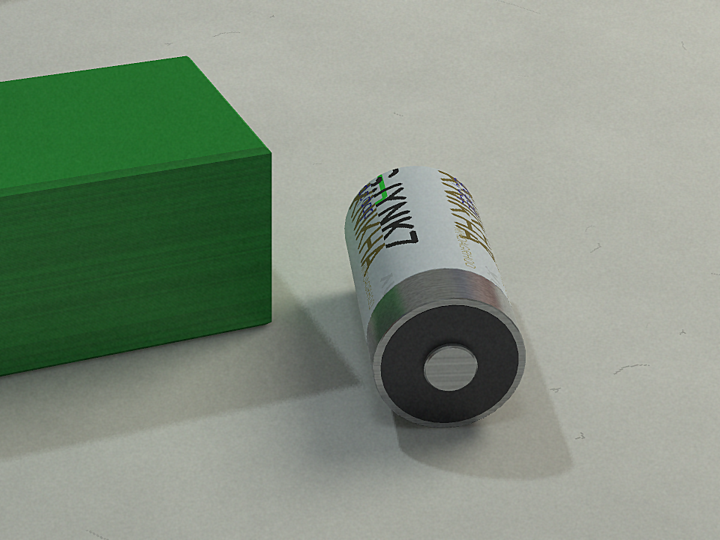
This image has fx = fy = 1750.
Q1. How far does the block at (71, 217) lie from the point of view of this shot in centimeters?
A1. 30.2 cm.

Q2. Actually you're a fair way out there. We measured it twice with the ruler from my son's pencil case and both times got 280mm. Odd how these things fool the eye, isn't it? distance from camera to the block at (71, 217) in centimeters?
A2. 28 cm.

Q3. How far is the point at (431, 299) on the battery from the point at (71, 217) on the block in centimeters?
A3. 6 cm.

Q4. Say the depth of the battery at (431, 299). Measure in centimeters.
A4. 26.9 cm.

